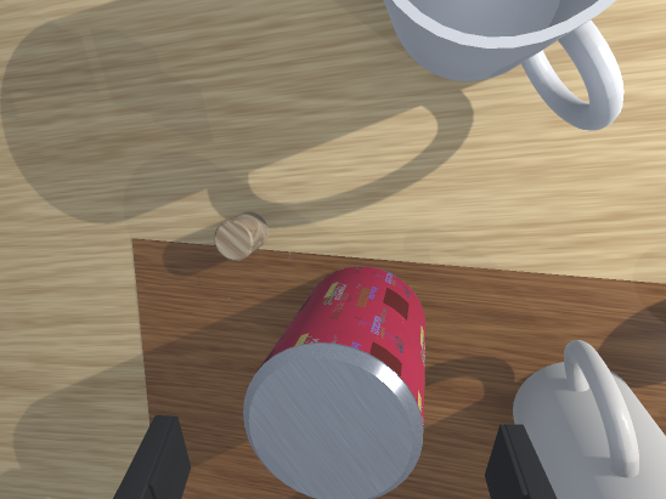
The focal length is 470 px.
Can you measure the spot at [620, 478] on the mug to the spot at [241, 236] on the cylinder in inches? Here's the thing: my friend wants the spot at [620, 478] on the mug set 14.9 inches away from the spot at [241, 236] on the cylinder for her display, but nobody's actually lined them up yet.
Close to 8.1 inches.
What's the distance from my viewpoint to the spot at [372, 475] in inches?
I'd say 7.3 inches.
